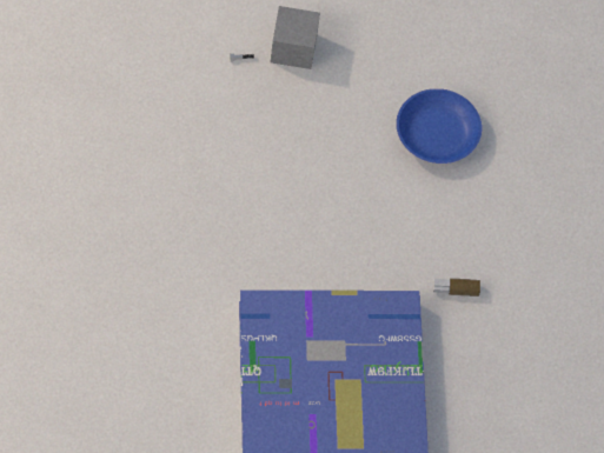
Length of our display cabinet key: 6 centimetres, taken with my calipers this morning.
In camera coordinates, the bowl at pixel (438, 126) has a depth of 299 centimetres.
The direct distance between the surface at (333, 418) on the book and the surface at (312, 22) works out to 42 centimetres.
